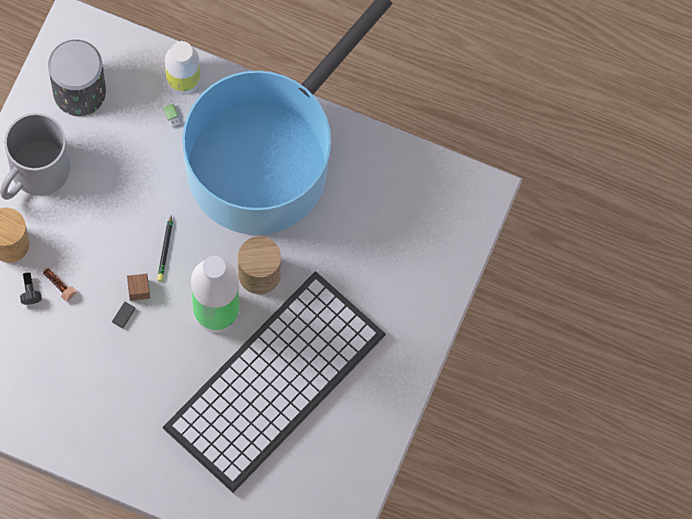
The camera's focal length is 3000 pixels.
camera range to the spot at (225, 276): 392 cm
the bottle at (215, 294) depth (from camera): 393 cm
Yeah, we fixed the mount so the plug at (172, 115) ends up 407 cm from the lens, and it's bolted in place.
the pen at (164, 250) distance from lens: 401 cm
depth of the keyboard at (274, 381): 395 cm
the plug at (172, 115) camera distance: 407 cm
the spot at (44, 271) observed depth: 400 cm
